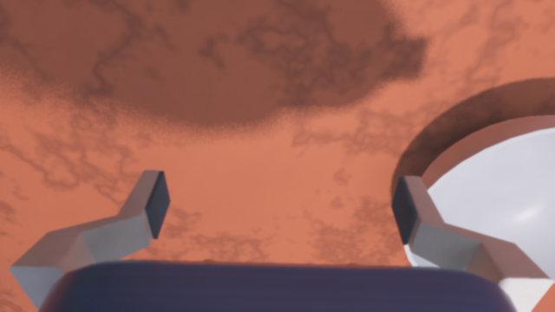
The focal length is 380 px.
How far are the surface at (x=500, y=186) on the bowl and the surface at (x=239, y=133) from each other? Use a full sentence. The surface at (x=500, y=186) on the bowl and the surface at (x=239, y=133) are 19 cm apart.
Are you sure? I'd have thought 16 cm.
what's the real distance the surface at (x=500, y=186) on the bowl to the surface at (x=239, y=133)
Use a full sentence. Measured point to point, the surface at (x=500, y=186) on the bowl and the surface at (x=239, y=133) are 19 cm apart.
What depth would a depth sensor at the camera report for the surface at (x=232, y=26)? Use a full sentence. The depth of the surface at (x=232, y=26) is 21 cm.
